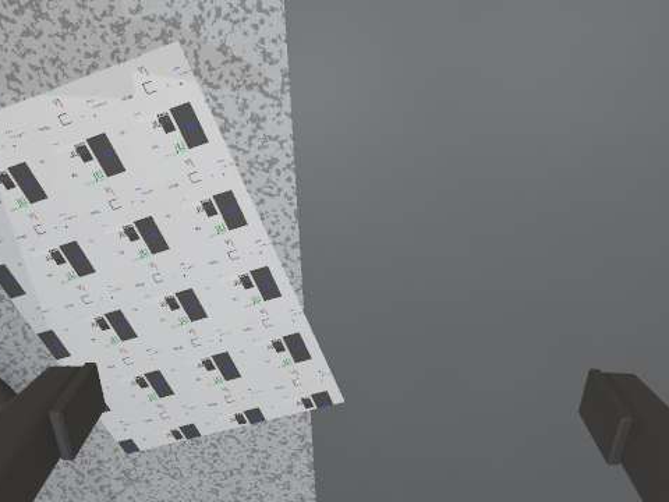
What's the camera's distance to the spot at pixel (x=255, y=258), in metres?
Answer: 0.385
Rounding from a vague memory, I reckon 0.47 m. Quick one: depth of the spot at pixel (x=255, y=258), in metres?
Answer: 0.385
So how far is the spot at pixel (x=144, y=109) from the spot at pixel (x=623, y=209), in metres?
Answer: 0.321
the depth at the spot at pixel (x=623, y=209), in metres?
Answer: 0.349
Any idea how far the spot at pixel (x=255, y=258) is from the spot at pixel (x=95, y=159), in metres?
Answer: 0.124
